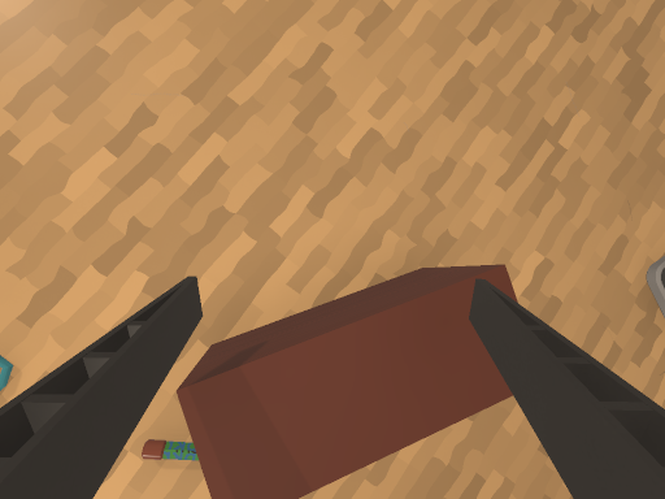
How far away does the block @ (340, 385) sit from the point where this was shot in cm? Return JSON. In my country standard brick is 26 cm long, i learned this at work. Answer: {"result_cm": 11}
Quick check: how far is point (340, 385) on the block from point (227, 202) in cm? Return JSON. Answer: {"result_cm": 10.7}
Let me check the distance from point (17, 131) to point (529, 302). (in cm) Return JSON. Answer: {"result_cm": 27.5}
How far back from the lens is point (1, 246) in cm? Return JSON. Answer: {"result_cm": 15.3}
